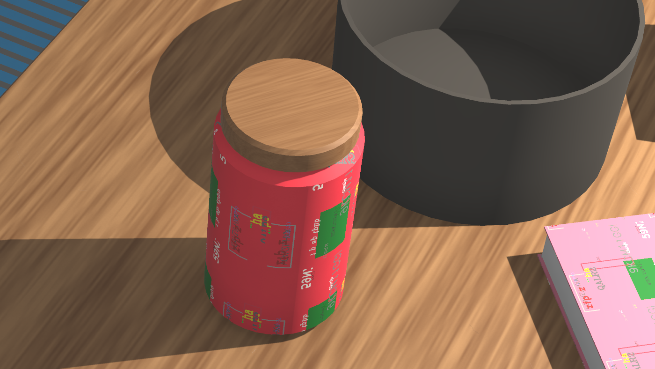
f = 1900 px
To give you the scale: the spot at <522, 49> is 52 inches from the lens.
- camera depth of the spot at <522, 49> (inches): 52
